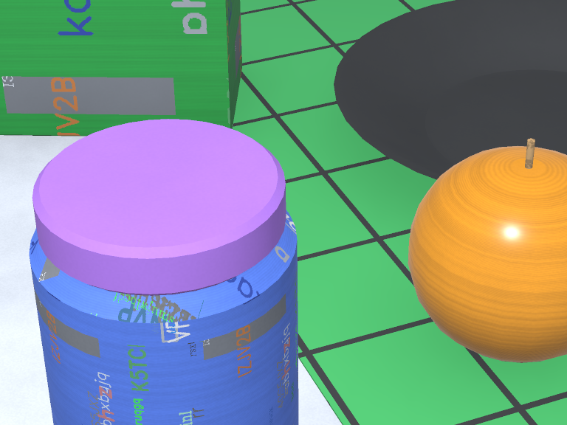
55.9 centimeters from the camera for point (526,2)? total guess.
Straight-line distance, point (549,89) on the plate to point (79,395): 33.7 centimeters.
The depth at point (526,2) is 66.4 centimeters.
